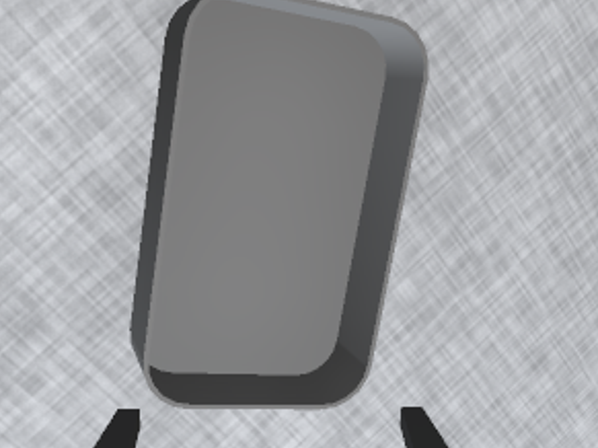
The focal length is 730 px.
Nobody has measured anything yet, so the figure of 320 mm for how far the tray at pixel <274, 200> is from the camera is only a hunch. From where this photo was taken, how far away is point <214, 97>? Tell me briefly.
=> Seen from the camera, point <214, 97> lies at a depth of 291 mm.
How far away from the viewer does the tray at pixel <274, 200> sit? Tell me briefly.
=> The distance from the camera to the tray at pixel <274, 200> is 309 mm.
